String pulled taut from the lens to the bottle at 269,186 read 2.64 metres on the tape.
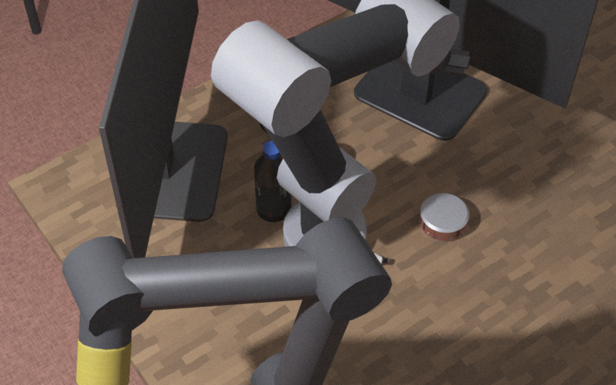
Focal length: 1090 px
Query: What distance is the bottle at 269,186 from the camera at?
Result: 2.64 metres
